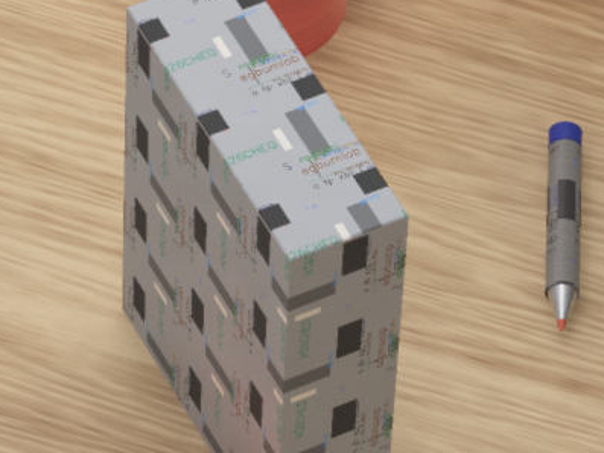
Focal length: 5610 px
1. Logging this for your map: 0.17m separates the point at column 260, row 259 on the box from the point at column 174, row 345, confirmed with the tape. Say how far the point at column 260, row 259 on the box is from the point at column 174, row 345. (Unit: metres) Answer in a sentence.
It comes to 0.17m.
